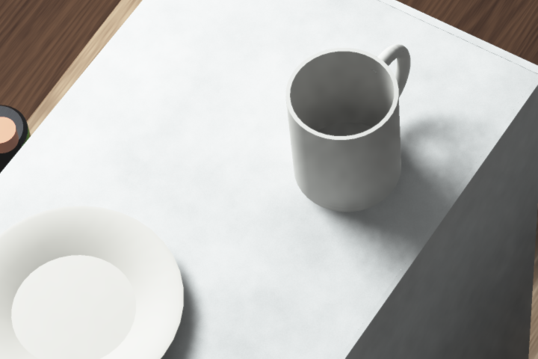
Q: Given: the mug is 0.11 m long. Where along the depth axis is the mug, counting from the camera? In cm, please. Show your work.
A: Real size: about 11.0 cm, as given
Endpoints: (348, 48), (348, 211)
Apparent size = 211 - 48 = 163 px
Focal length: about 2170 px
Depth = focal length * real size / apparent size = 2170 * 11.0 / 163 = 146.4 cm
